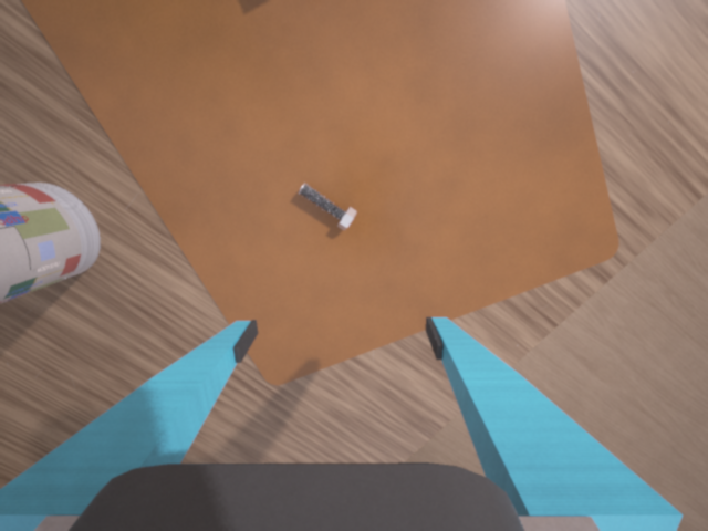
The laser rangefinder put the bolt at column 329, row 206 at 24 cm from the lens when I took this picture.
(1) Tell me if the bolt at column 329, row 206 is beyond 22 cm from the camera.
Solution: yep
